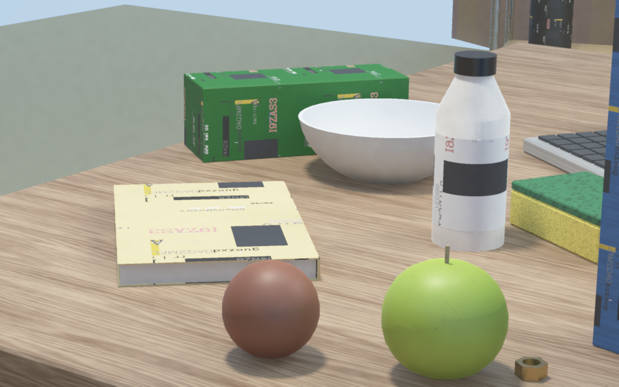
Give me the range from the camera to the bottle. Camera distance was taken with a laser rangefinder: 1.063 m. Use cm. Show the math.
Depth ~ 106.3 cm (from the question)
There's nothing to calculate: the depth is 106.3 cm.
